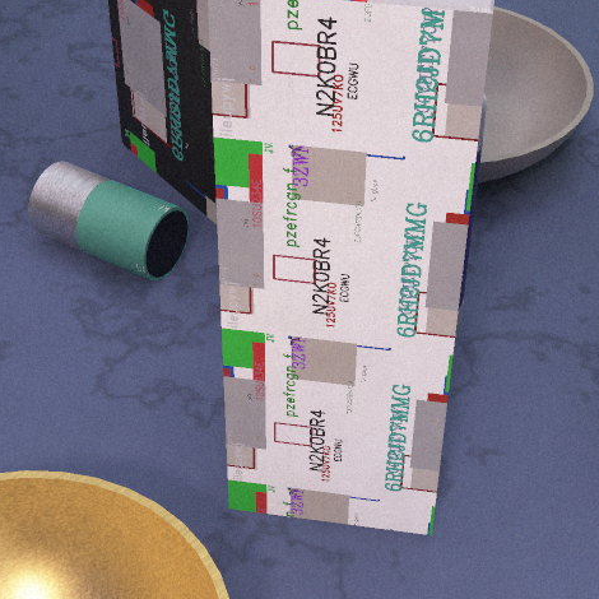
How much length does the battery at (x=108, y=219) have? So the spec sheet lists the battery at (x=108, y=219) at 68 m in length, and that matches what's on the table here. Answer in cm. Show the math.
68 m can't be right, so I'll go by the picture.
Distance from the camera ≈ 56.8 cm
Endpoints: (32, 190), (182, 250)
Apparent span = √((182 − 32)² + (250 − 190)²) = 162 px
Focal length ≈ 1340 px
Real span = distance from the camera × apparent span / focal length = 56.8 × 162 / 1340 = 6.9 cm
